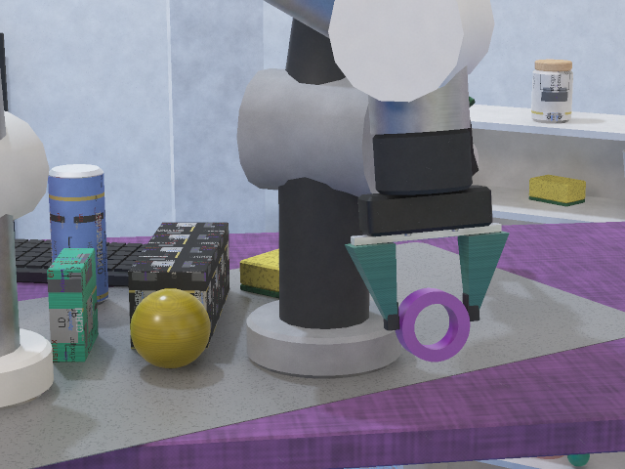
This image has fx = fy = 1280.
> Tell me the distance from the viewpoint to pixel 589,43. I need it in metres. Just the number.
4.938
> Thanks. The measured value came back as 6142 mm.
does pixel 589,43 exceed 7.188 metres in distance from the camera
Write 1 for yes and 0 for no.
0
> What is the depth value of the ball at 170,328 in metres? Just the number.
1.299
